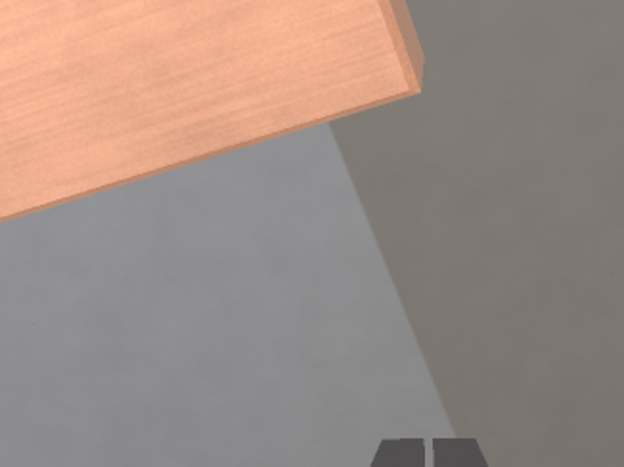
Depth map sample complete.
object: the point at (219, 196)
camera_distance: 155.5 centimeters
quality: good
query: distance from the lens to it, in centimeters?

155.5

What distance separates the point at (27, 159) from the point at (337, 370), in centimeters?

143.9

